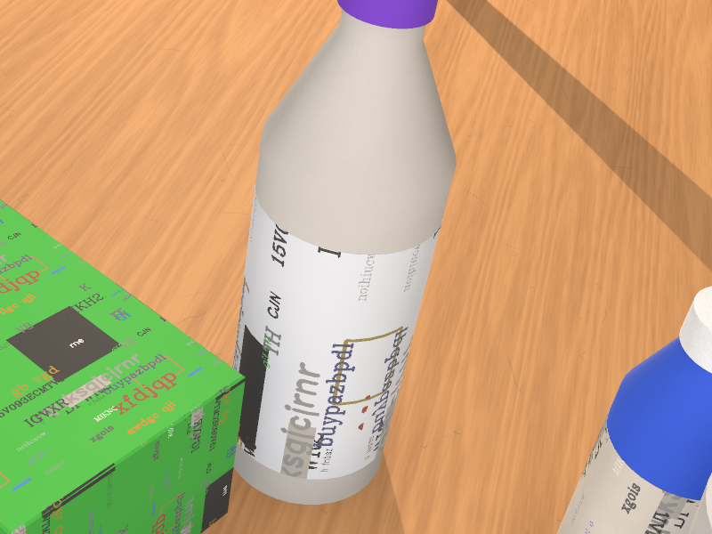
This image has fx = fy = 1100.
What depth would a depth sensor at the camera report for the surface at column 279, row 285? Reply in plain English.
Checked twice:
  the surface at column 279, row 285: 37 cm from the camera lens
37 cm.

